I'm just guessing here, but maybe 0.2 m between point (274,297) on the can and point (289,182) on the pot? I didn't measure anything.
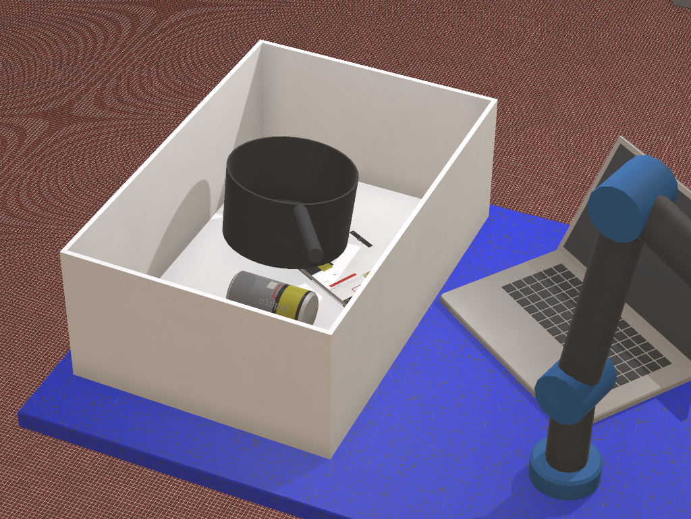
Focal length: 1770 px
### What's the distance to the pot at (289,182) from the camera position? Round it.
2.8 m

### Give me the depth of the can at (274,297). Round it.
2.5 m

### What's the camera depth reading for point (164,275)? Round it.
2.7 m

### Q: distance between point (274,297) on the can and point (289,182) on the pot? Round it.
0.3 m

